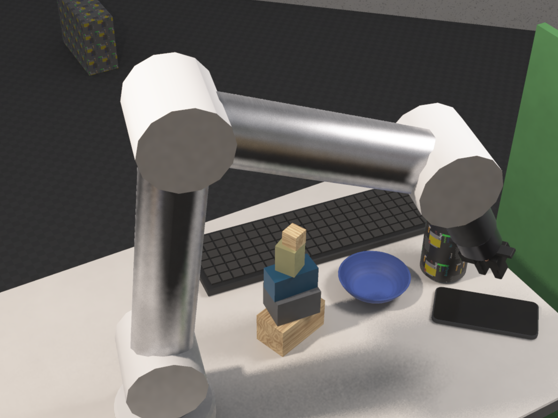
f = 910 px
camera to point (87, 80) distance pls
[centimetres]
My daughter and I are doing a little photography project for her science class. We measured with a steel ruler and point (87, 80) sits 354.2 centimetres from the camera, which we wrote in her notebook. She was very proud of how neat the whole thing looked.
354.2 cm

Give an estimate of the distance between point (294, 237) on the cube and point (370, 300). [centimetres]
21.3 cm

